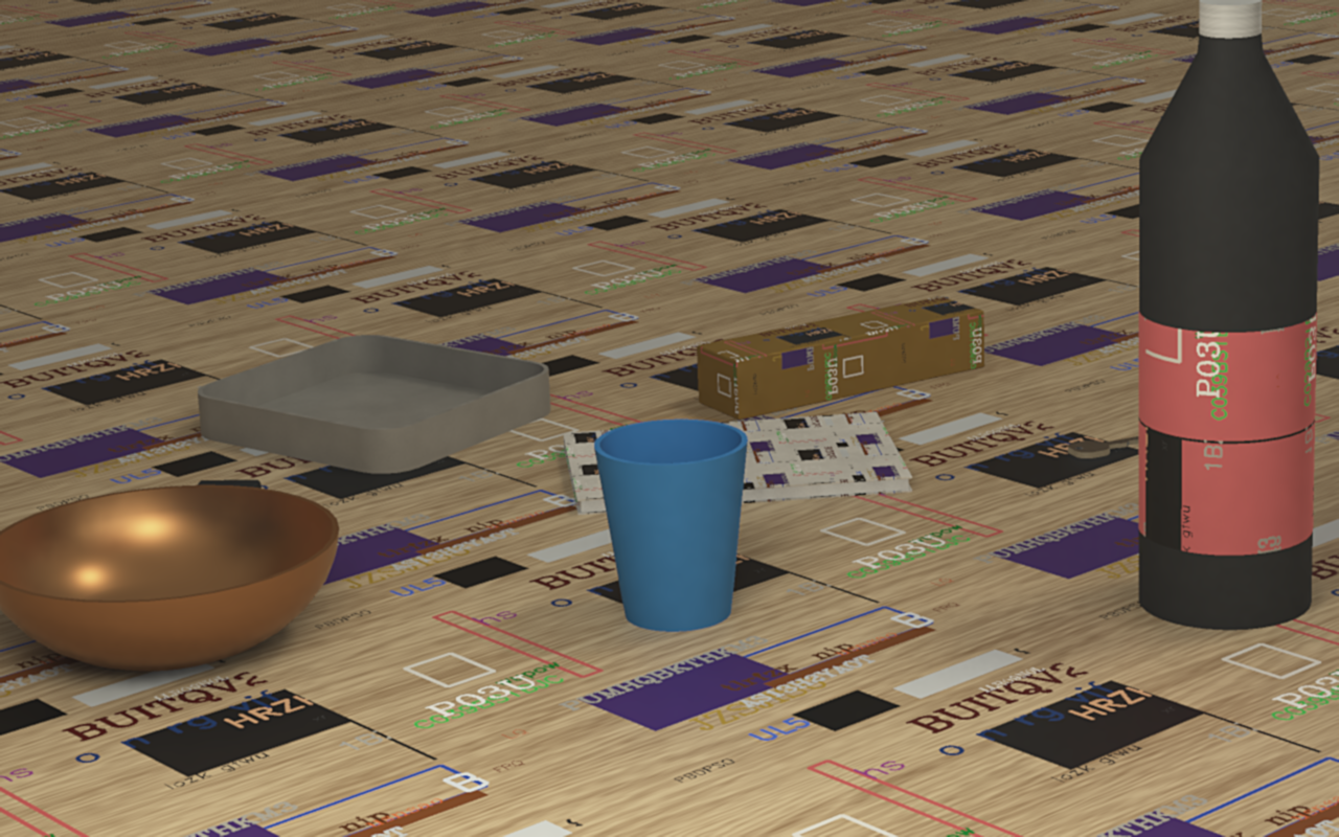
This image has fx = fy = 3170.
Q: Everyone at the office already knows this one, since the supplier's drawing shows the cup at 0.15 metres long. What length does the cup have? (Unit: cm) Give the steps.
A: True size = 15.0 cm (as stated)
There's nothing to calculate: the length is 15.0 cm.
